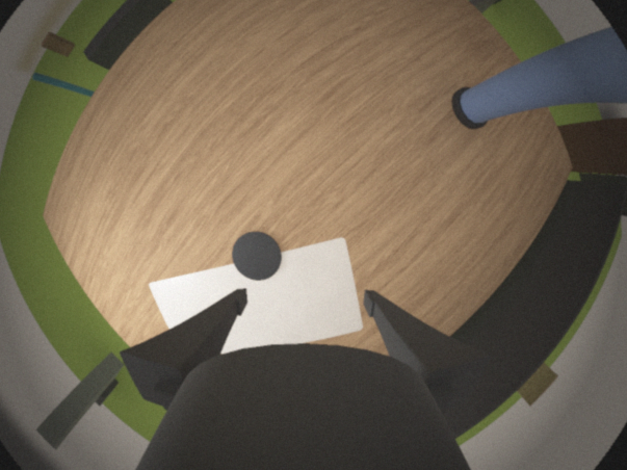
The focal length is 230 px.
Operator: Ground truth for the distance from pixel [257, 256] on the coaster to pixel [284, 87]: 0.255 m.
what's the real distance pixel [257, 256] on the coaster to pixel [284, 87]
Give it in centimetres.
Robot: 25.5
